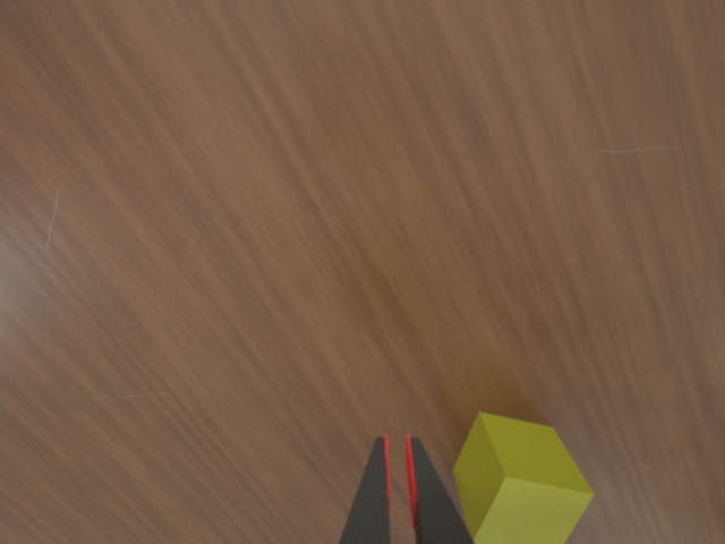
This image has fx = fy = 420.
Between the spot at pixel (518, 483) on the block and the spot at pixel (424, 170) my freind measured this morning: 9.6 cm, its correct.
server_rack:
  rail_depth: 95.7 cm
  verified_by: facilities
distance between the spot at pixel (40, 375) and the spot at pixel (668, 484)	23.5 cm
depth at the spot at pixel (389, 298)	13.3 cm
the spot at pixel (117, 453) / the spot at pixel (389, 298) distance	11.7 cm
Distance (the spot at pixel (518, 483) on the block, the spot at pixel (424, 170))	9.6 cm
